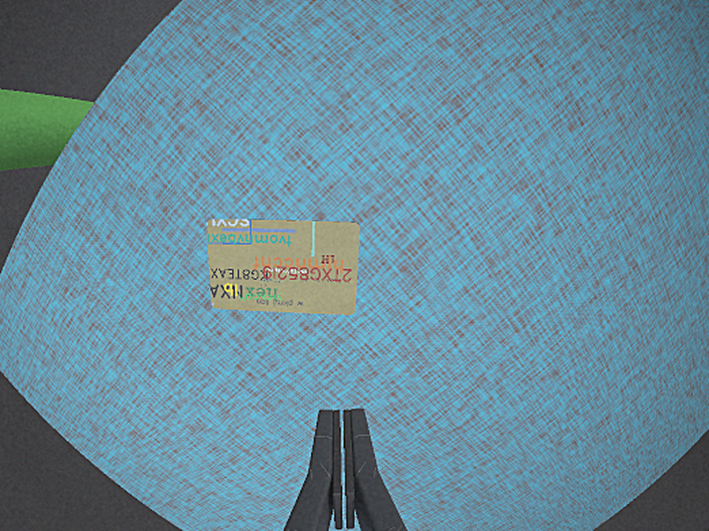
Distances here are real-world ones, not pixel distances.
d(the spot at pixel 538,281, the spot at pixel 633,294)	3.5 in
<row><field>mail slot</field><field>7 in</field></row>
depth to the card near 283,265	8.2 in
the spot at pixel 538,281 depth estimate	8.6 in
